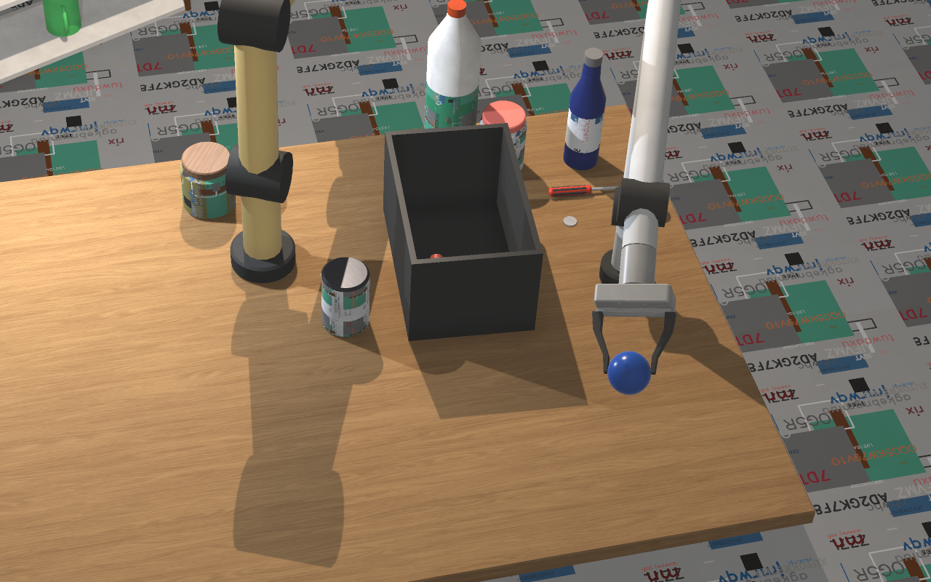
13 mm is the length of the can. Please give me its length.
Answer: I think there's been a mix-up: it looks like 13 cm, not 13 mm.
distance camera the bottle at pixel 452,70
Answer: 295 cm
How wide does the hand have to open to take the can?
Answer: 7 cm
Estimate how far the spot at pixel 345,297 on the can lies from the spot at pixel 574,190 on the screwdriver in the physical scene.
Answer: 51 cm
